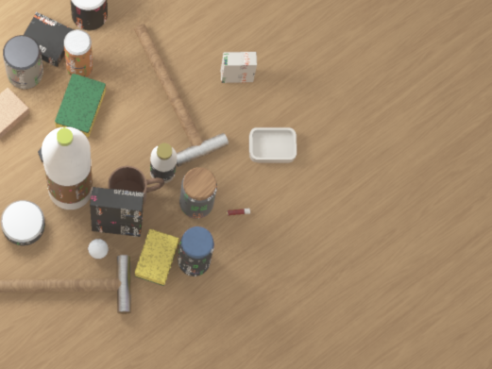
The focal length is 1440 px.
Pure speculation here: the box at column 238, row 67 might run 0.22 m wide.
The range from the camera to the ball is 2.77 m.
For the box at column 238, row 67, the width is 0.07 m.
